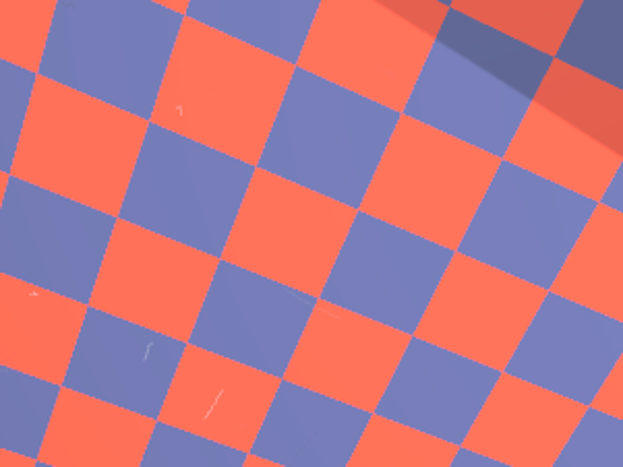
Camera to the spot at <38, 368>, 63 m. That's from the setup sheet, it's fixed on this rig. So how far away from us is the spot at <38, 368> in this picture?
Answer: I think there's been a mix-up: it looks like 0.393 m, not 63 m.
